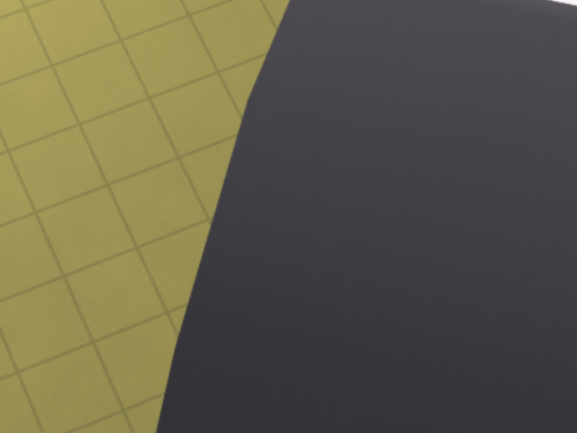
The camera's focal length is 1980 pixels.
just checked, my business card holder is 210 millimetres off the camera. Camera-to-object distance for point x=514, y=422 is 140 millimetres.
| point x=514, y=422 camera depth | 140 millimetres |
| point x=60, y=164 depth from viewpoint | 443 millimetres |
